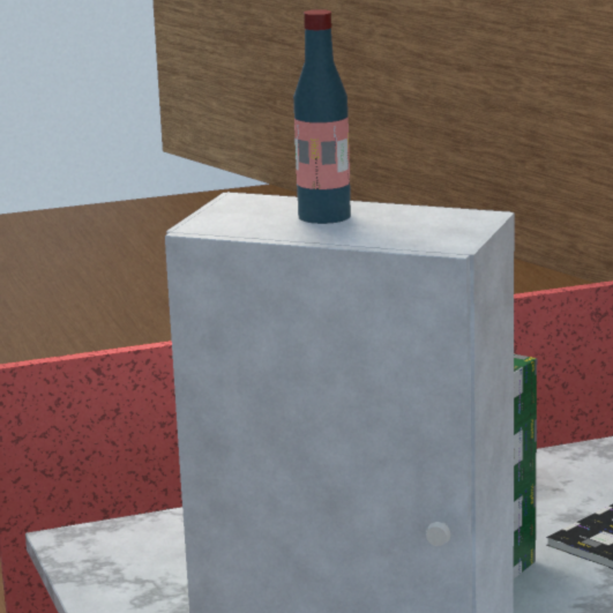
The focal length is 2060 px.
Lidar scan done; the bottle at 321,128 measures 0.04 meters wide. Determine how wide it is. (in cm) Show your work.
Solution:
Actual span = 4.0 cm (as stated)
No estimate is needed, so the answer is 4.0 cm.
